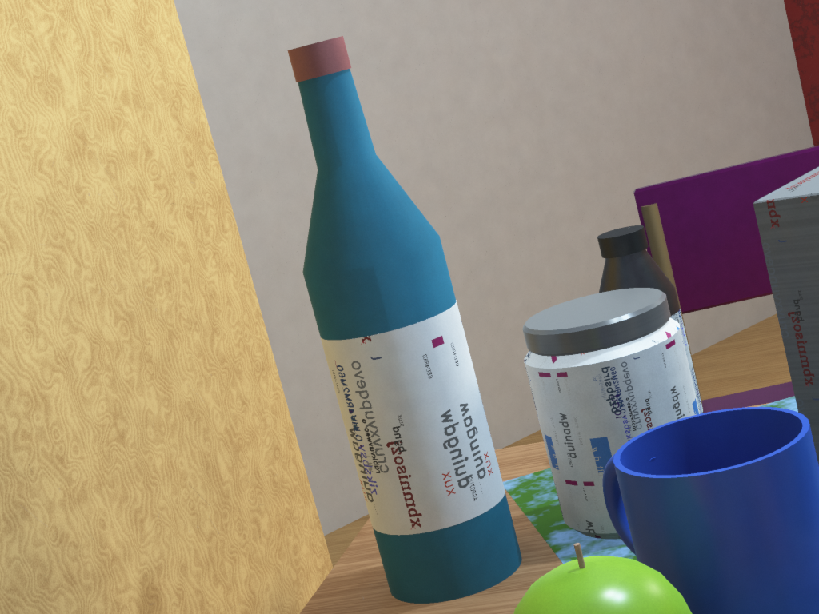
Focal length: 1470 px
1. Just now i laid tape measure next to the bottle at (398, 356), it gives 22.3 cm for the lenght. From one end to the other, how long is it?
22.3 cm, going by the figure you gave.
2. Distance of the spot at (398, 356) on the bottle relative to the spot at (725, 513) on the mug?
I get 15.3 cm.
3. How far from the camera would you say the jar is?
57.9 cm from the camera.
